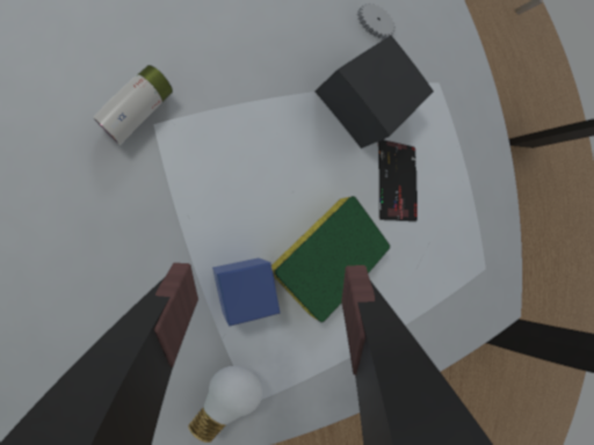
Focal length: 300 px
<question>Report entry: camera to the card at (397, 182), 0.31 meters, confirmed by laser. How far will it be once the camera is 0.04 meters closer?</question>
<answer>0.27 meters</answer>
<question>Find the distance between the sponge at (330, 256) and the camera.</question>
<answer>0.252 meters</answer>
